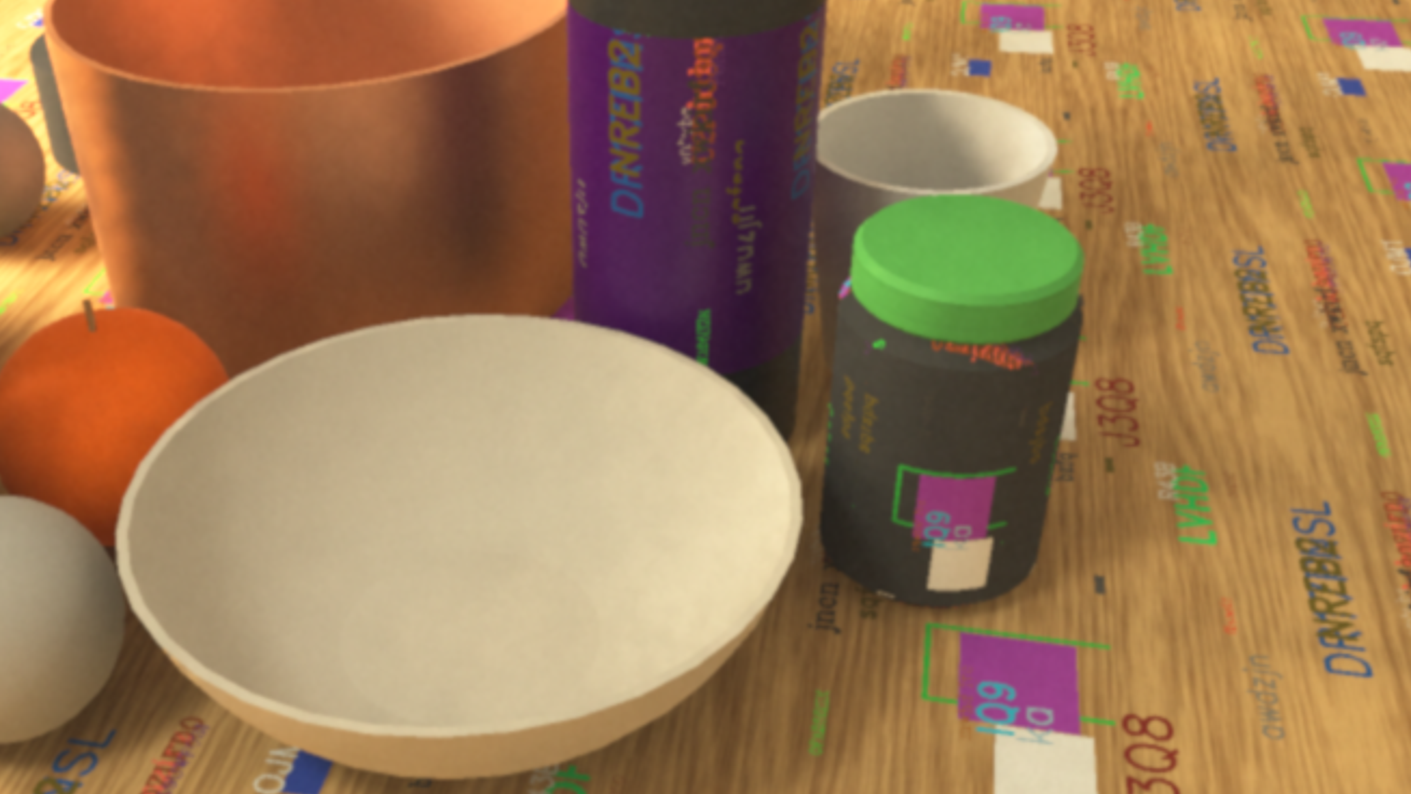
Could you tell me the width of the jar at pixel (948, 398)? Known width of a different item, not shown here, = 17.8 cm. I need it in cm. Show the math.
Depth ≈ 44.0 cm
Endpoints: (831, 388), (1065, 414)
Apparent size = sqrt((1065 - 831)^2 + (414 - 388)^2) = 235 px
Focal length ≈ 1610 px
Real size = depth * apparent size / focal length = 44.0 * 235 / 1610 = 6.4 cm
